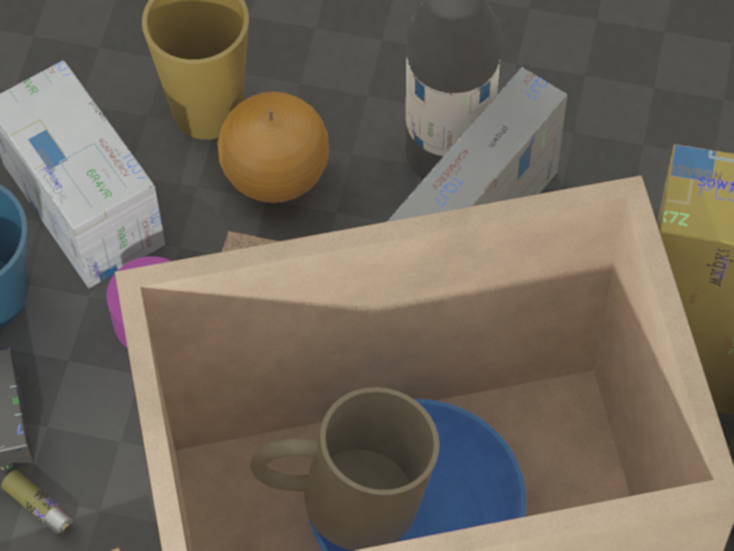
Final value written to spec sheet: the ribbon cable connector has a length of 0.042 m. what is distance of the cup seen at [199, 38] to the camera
1.46 m
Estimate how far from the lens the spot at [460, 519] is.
1.33 m
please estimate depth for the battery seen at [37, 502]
1.33 m
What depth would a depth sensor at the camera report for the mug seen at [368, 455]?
1.31 m
